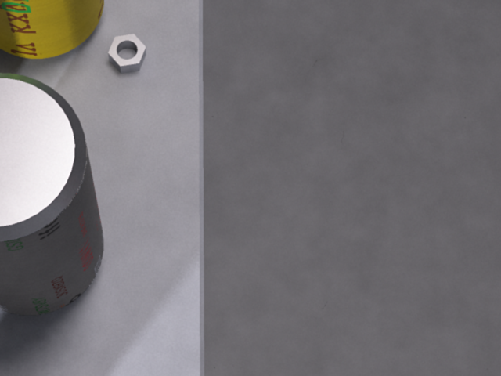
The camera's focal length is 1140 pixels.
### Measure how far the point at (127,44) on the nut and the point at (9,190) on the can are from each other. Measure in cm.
17 cm

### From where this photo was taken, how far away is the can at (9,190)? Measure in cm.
40.9 cm

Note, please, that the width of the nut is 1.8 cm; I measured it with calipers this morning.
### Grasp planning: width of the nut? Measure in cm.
1.8 cm

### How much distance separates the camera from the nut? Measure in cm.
56.6 cm

